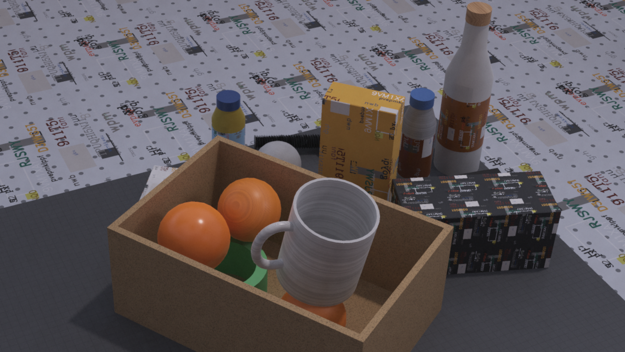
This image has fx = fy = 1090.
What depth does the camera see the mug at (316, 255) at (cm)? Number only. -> 106
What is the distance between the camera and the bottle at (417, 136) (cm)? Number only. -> 134.6
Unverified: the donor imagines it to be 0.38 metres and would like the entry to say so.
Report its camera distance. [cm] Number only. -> 134.6
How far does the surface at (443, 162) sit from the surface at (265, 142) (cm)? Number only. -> 23.2
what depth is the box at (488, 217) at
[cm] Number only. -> 122.4
